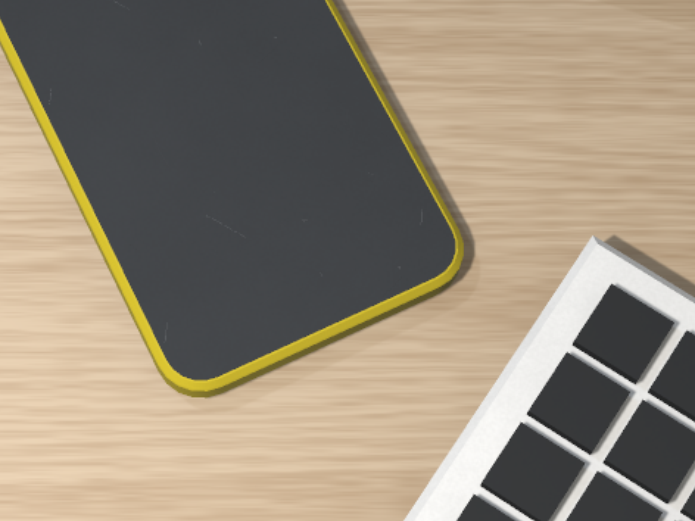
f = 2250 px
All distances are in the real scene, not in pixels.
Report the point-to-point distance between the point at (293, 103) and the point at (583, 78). 7 cm
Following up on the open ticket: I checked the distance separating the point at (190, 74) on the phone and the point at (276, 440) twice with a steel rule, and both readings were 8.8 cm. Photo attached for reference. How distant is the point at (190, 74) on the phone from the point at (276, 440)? 8.8 cm
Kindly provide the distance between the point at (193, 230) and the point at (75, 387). 4.4 cm
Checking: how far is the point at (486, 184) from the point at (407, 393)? 5.4 cm
